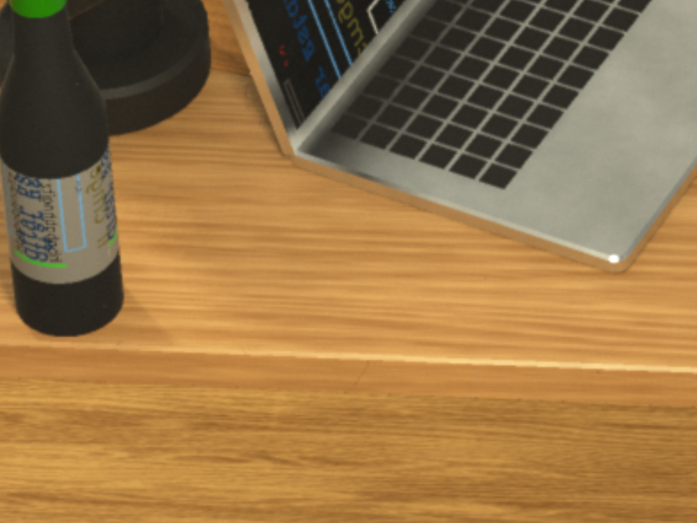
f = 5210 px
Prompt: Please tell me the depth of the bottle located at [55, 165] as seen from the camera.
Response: 2.76 meters

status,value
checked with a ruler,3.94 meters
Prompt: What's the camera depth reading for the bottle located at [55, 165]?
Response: 3.94 meters

